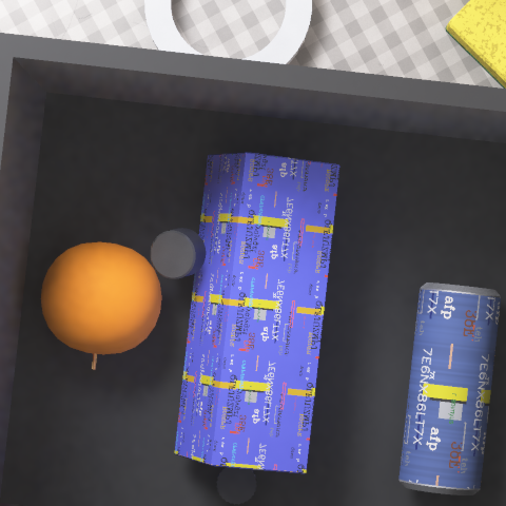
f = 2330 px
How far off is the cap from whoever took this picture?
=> 1.52 m
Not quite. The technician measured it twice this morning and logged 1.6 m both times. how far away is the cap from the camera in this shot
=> 1.6 m
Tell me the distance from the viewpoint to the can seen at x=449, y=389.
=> 1.56 m
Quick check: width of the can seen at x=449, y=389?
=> 0.05 m
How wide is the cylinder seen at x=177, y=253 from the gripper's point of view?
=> 0.04 m
